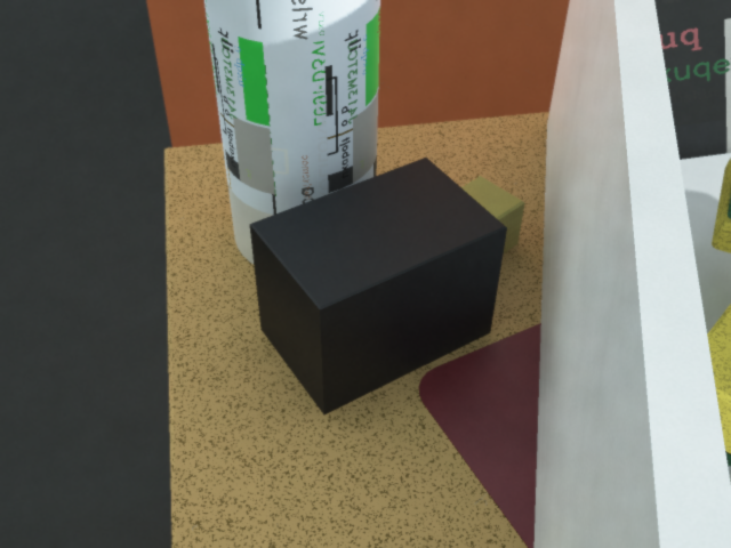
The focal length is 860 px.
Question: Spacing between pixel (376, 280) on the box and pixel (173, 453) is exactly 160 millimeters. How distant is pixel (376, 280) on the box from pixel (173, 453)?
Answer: 160 millimeters

